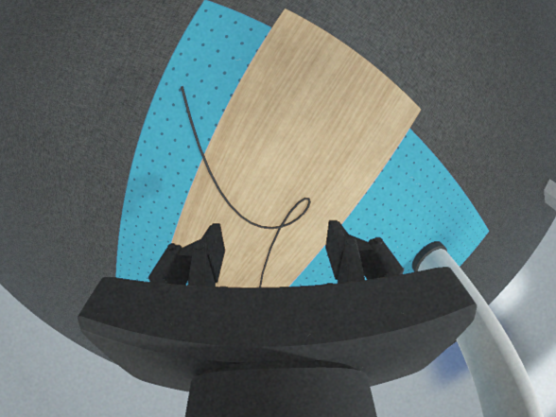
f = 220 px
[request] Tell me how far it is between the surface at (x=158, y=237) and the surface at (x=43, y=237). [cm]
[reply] 196.4 cm.
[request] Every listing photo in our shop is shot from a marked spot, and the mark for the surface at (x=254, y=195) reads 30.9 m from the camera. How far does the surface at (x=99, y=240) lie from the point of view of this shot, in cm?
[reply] 115.2 cm.
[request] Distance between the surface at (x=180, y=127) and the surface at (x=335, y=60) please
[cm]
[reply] 21.3 cm.
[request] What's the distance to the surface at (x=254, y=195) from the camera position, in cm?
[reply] About 30.9 cm, going by the photo. Is 30.9 m a typo?
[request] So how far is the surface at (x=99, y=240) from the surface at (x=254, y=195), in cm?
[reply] 146.4 cm.
